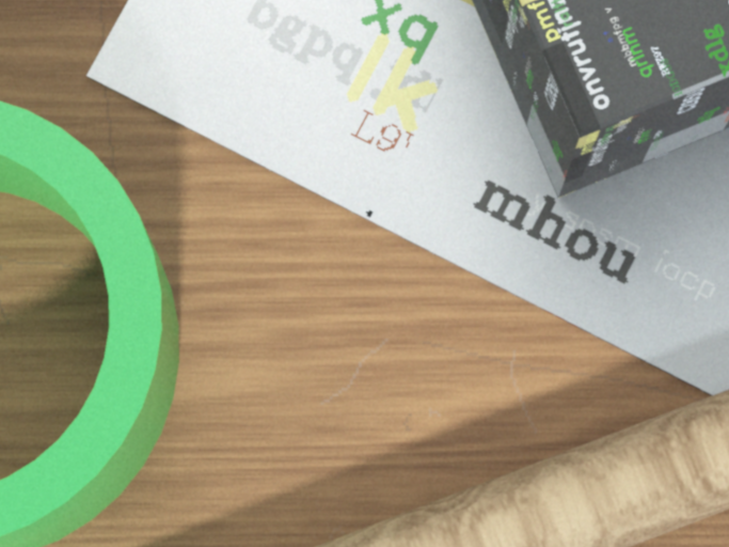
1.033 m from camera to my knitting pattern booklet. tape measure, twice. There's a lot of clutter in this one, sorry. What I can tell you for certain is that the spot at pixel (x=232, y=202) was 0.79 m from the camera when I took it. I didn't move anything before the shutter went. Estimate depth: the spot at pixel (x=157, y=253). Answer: roughly 0.787 m
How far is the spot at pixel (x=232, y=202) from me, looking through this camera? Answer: 0.79 m
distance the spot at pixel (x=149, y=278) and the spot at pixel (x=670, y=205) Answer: roughly 0.176 m
